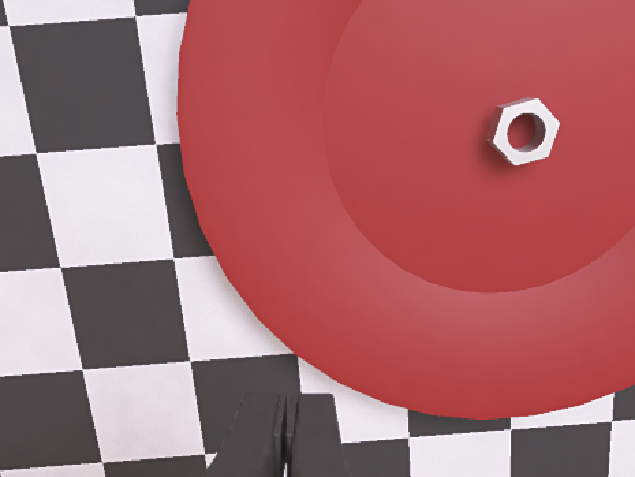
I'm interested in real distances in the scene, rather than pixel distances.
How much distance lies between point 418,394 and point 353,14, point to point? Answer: Somewhere around 0.134 m.
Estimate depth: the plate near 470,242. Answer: The depth is 0.227 m.
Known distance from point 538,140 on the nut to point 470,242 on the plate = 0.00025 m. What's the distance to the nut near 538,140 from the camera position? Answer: I'd say 0.211 m.
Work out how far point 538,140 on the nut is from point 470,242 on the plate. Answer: That 0.00025 m doesn't fit this picture. I'd estimate 0.042 m.
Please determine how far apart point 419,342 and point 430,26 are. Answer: About 0.109 m, straight-line.
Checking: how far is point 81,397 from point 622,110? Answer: roughly 0.224 m
